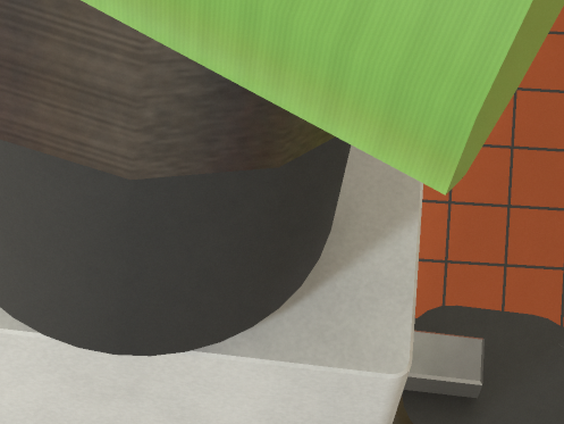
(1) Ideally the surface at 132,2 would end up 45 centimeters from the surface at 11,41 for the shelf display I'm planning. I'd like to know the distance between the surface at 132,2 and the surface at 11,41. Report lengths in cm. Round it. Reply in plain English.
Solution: Approximately 4 centimeters.
